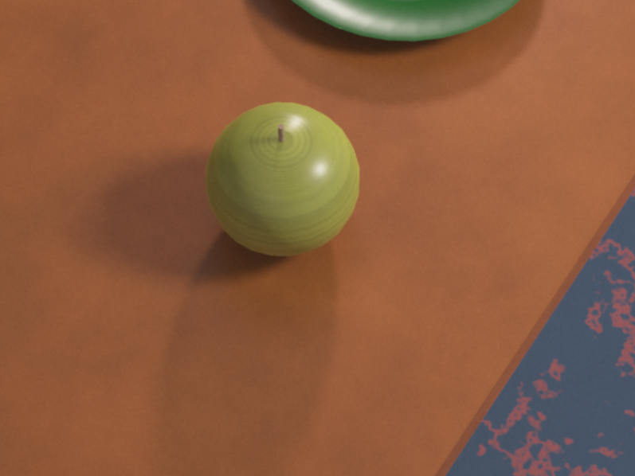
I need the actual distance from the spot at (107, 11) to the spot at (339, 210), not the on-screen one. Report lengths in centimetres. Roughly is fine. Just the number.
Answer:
19
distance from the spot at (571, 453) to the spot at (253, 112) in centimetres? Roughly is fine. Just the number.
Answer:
83
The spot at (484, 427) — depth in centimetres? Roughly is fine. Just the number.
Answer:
145
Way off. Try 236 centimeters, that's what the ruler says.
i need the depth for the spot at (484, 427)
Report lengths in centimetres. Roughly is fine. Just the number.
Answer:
236
